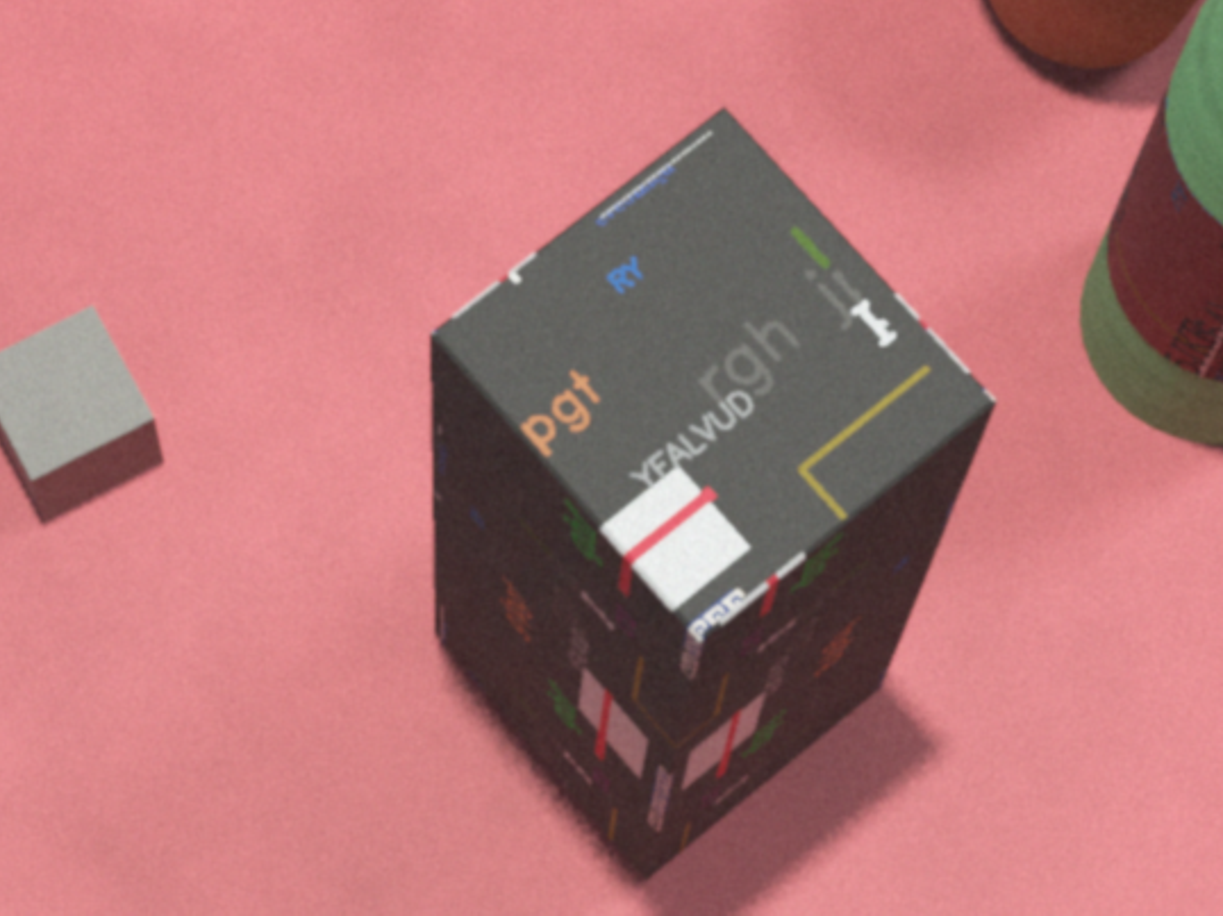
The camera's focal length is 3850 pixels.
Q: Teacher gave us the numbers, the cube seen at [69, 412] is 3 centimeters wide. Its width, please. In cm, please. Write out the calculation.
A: Actual span ≈ 3.0 cm (given)
So the width is 3.0 cm.
